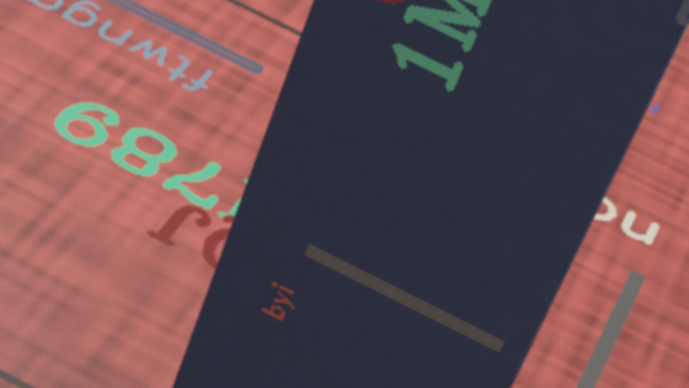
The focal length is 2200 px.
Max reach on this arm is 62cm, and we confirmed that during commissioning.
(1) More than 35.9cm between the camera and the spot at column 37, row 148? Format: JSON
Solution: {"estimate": true}
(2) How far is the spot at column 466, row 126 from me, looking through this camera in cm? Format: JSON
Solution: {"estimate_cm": 28.4}
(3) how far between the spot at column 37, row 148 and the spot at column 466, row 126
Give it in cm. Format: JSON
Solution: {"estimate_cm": 21.7}
